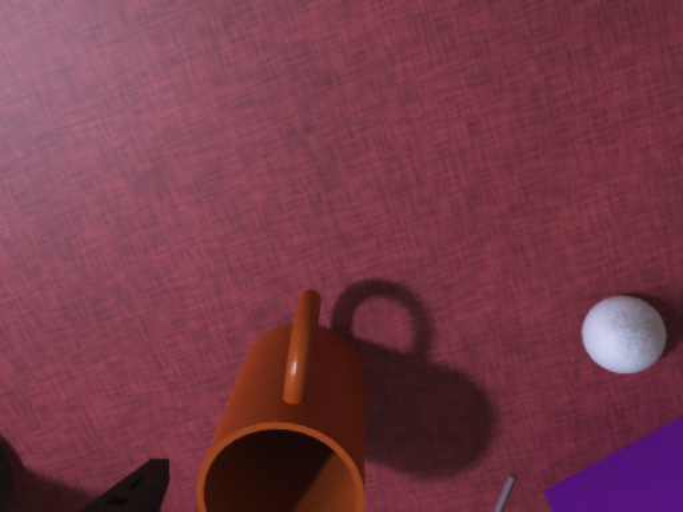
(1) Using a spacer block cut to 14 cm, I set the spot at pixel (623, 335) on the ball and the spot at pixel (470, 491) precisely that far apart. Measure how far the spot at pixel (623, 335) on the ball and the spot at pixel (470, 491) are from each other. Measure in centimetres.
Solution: 14
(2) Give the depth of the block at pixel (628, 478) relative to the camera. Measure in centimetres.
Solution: 37.2
